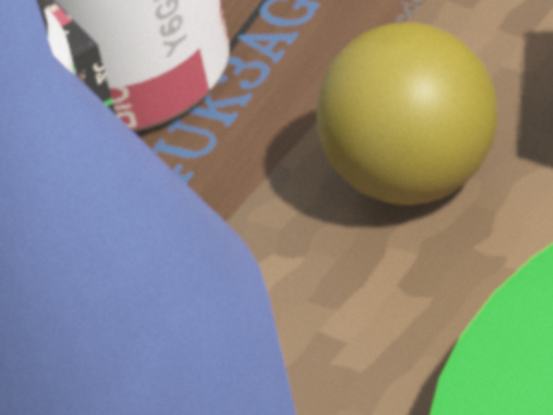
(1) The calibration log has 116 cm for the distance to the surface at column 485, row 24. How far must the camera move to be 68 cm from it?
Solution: 48 cm
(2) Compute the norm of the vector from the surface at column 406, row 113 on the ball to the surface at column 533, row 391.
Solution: 11 cm
